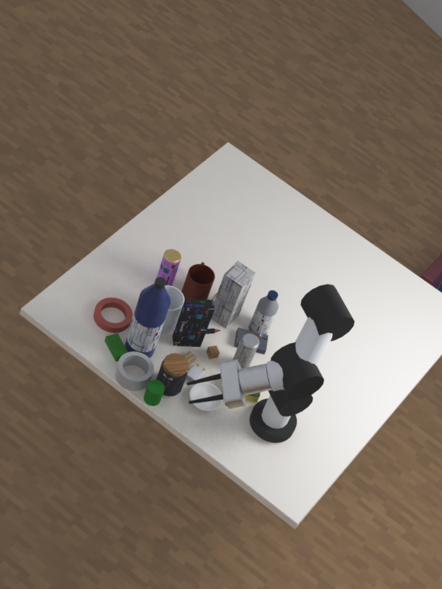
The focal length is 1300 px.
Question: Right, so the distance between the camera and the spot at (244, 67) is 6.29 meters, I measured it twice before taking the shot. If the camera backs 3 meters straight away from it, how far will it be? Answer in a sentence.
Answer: Going by the figure you gave, it's 9.29 meters.

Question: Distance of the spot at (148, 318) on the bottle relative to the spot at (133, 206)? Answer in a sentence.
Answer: I get 1.76 meters.

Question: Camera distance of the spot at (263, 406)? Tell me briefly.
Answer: 3.97 meters from the camera.

